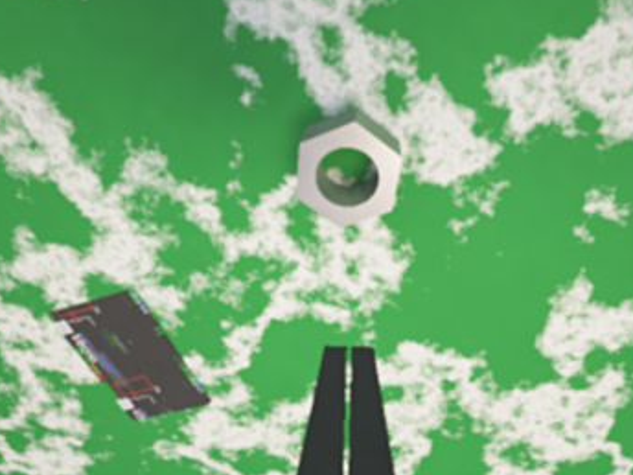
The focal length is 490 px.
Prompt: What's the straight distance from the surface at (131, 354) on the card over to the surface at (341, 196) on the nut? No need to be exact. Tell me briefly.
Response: That's roughly 16 cm.

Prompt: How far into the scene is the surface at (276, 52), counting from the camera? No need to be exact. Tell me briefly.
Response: It's 19 cm away.

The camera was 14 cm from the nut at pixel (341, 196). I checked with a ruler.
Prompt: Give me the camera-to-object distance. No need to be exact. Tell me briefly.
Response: The depth is 14 cm.

